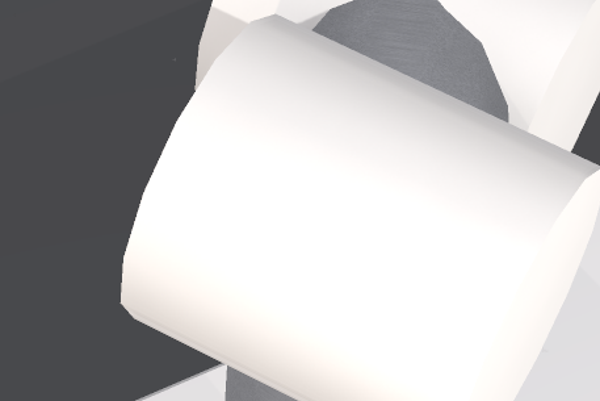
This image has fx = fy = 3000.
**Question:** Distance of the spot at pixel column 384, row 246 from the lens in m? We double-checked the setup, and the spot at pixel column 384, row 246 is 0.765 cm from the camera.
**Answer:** About 0.765 meters, going by the photo. Is 0.765 cm a typo?

